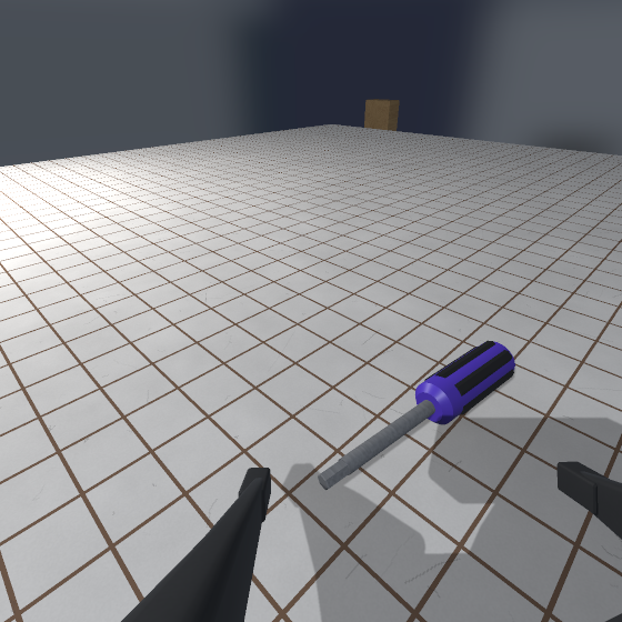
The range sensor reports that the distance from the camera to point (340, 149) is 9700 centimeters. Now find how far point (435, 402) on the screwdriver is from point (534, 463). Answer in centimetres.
4.3 centimeters
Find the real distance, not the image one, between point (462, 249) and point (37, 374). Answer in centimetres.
31.5 centimeters
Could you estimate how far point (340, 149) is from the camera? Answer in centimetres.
Roughly 77 centimeters. The 9700 centimeters figure must have the wrong number or unit.
